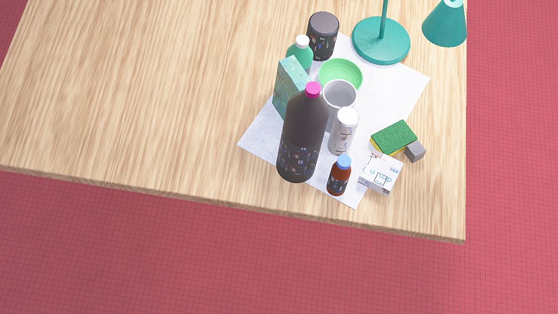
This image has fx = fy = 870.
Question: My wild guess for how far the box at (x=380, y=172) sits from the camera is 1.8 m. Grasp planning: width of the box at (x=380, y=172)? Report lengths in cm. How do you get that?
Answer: Depth ~ 191.5 cm
Edge pixels: (365, 165), (395, 180)
Size in pixels = sqrt((395 - 365)**2 + (180 - 165)**2) = 34 px
Physical size = depth * size in pixels / focal length = 191.5 * 34 / 870 = 7.5 cm
